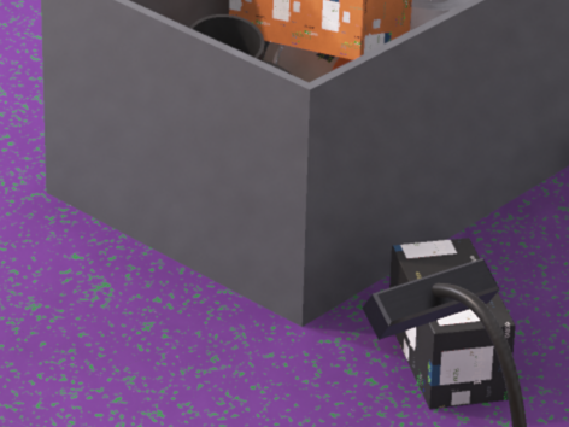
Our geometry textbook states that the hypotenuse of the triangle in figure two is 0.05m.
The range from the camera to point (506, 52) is 2.2m.
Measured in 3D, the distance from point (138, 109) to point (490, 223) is 0.3m.
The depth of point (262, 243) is 2.1m.
